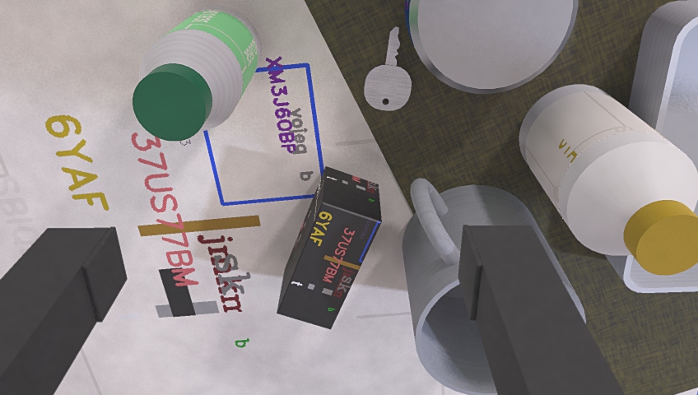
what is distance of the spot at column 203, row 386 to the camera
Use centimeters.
45.5
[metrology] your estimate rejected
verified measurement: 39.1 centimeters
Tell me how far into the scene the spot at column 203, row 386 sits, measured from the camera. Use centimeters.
39.1
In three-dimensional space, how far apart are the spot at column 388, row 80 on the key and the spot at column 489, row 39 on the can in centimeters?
5.6
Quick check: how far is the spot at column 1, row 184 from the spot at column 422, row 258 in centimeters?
23.7
